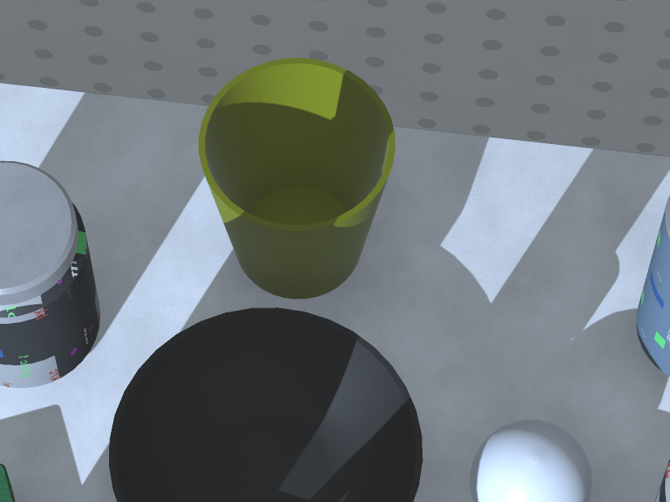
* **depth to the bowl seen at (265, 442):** 1187 millimetres
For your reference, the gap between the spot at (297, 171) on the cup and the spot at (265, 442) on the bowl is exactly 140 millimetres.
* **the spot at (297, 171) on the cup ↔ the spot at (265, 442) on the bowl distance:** 140 millimetres
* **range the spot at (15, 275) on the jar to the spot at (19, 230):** 22 millimetres
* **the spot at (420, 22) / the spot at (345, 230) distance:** 339 millimetres
